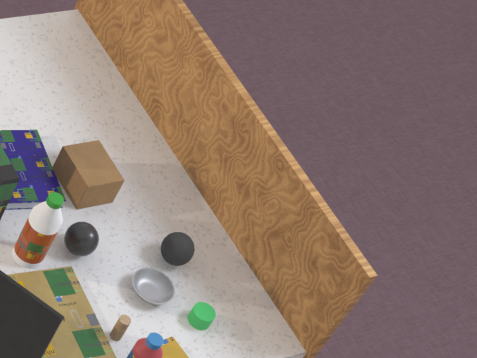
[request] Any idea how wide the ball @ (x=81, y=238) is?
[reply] Approximately 0.2 feet
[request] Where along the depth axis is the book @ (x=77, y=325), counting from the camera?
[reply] Approximately 9.7 feet
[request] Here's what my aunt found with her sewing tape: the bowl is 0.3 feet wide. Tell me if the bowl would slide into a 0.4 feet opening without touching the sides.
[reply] Yes
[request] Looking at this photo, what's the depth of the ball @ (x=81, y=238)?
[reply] Approximately 10.6 feet
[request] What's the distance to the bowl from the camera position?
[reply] Approximately 10.8 feet
